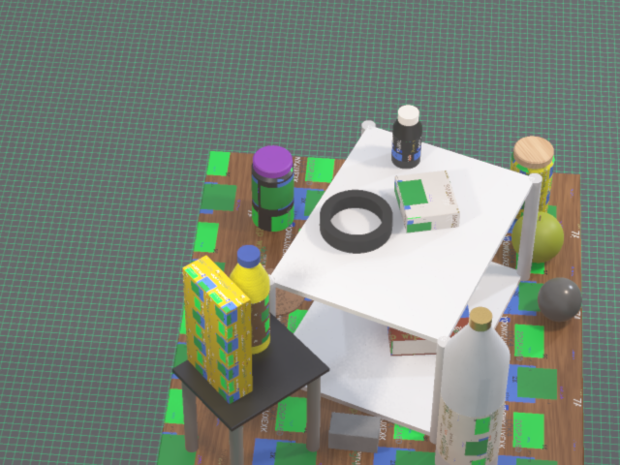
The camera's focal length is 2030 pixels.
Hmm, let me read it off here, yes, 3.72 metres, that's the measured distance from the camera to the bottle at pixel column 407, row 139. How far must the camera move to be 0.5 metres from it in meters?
3.22 metres
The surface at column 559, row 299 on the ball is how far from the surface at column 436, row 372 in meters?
0.39 metres
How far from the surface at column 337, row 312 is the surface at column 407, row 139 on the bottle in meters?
0.38 metres
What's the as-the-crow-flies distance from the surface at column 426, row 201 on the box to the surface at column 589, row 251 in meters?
1.55 metres
